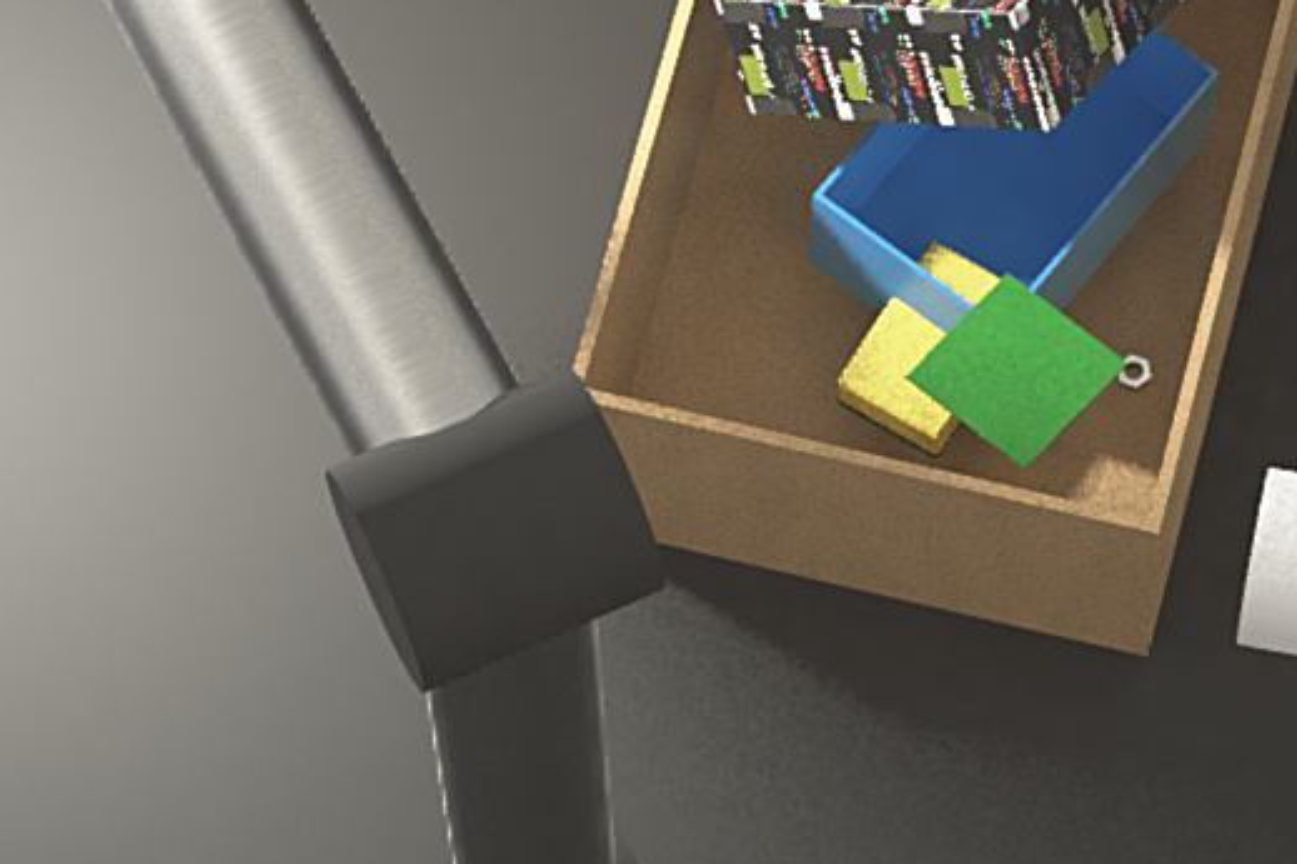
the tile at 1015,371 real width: 0.08 meters.
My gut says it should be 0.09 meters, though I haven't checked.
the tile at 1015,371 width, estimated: 0.08 meters.
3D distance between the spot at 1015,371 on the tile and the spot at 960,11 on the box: 0.21 meters.
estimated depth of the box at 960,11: 3.32 meters.
